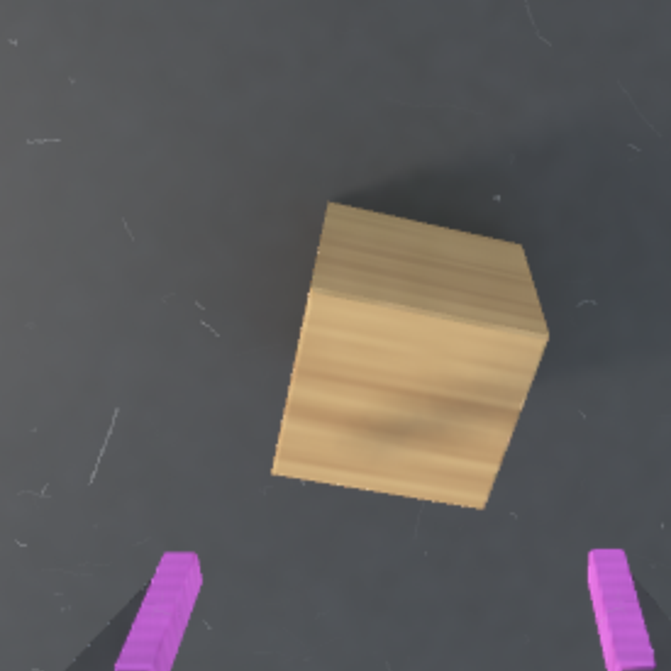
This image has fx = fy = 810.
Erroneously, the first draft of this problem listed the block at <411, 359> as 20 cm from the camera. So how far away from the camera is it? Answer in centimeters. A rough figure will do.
approx. 15 cm

